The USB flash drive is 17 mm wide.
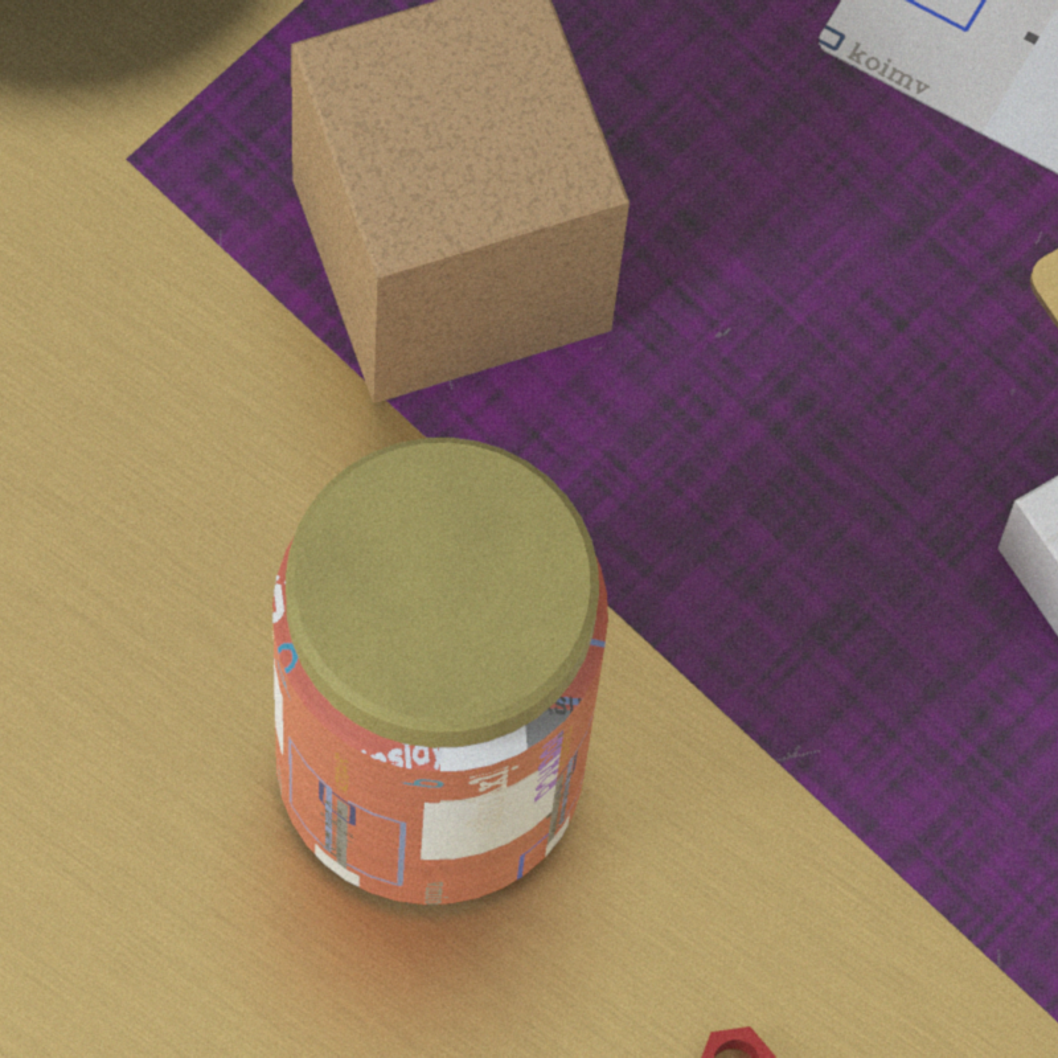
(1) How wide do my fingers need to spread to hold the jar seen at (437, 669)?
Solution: 70 mm
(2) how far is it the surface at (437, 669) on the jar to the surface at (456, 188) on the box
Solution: 142 mm
